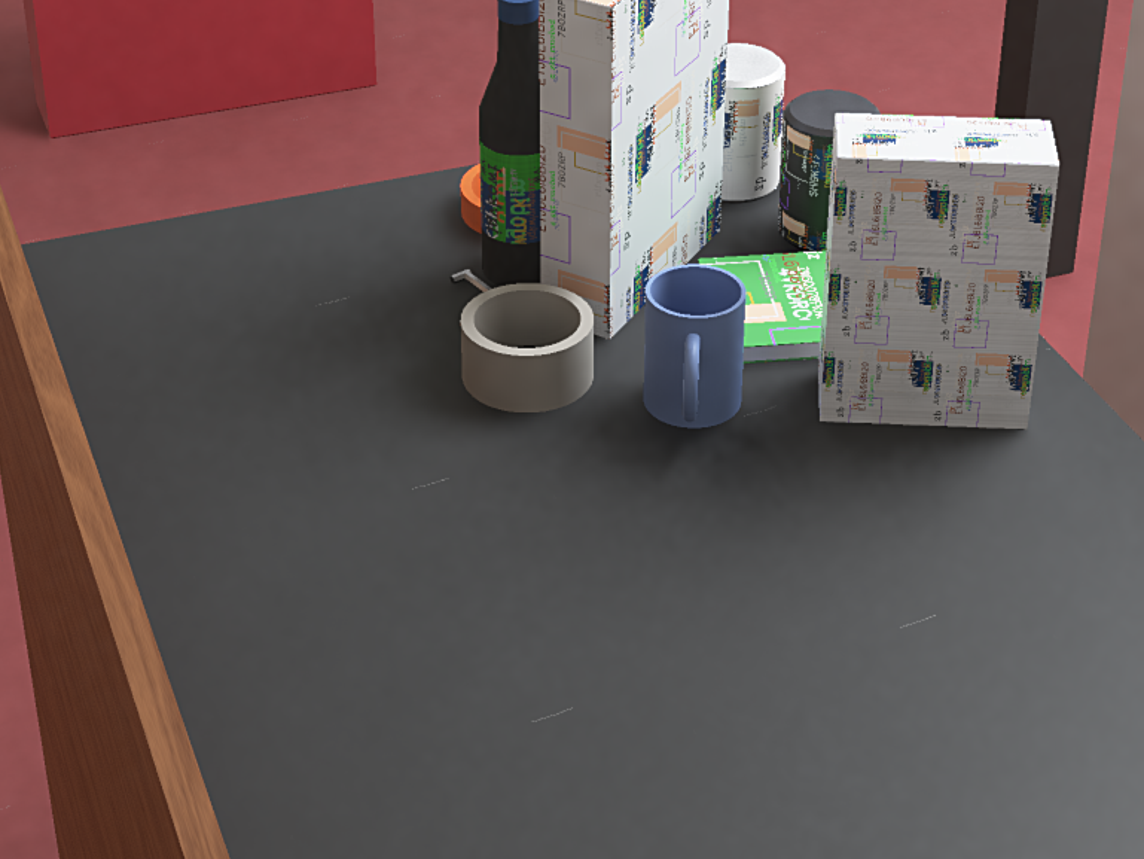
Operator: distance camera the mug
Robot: 162 centimetres
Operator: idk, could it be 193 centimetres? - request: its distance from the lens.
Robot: 162 centimetres
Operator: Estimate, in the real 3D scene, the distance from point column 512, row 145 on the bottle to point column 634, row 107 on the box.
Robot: 11 centimetres
